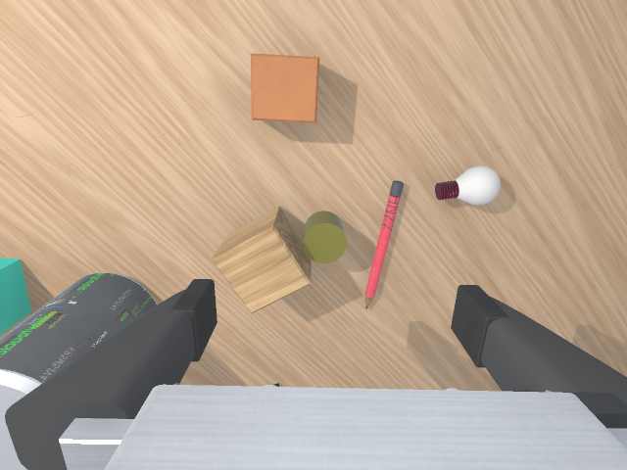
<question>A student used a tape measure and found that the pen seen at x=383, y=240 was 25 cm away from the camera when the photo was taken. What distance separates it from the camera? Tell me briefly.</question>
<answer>25 cm.</answer>
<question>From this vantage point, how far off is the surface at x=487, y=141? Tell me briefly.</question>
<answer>Depth: 23 cm.</answer>
